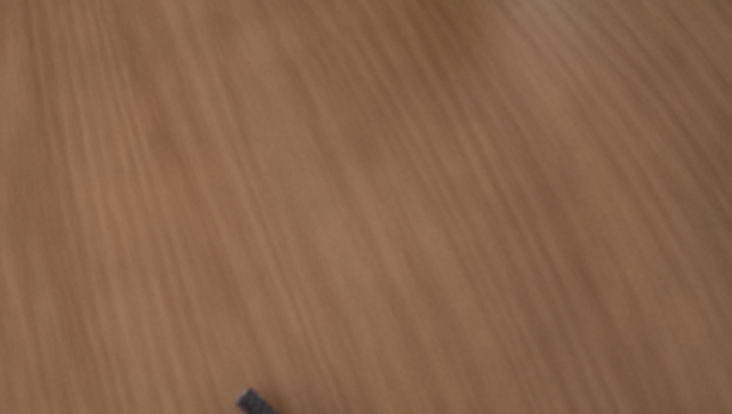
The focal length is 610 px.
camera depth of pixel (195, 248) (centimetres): 15.4
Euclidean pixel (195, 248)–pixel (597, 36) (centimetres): 12.4
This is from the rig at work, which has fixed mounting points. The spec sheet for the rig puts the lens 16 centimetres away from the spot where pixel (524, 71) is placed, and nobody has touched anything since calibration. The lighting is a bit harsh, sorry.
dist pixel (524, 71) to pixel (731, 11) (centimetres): 7.3
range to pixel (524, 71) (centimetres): 16
